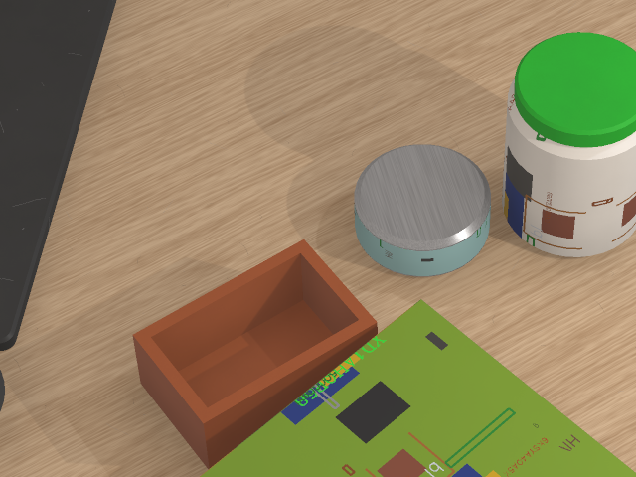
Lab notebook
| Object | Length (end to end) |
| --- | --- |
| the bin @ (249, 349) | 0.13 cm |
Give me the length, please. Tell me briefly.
I think there's been a mix-up: it looks like 0.13 m, not 0.13 cm.
